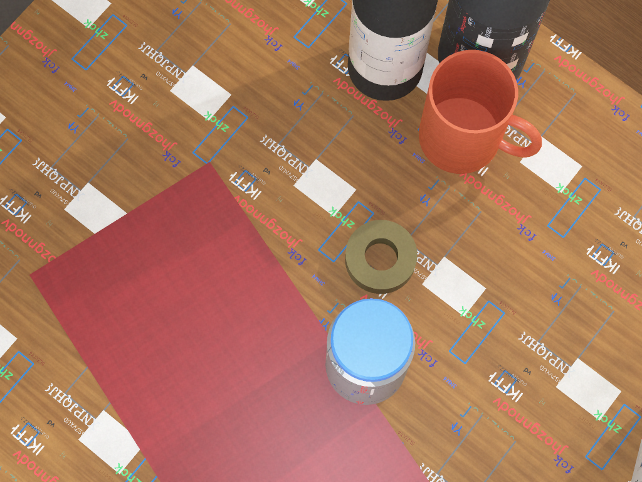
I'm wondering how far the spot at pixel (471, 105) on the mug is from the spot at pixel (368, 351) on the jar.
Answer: Looks like 32 centimetres.
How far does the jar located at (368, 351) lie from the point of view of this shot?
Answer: Depth: 112 centimetres.
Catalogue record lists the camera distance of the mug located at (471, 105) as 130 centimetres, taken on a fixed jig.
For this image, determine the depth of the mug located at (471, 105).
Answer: That's given as 130 centimetres.
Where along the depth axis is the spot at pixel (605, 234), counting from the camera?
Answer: 127 centimetres.
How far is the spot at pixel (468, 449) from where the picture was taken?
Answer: It's 121 centimetres away.
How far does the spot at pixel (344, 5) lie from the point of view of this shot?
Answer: The depth is 133 centimetres.
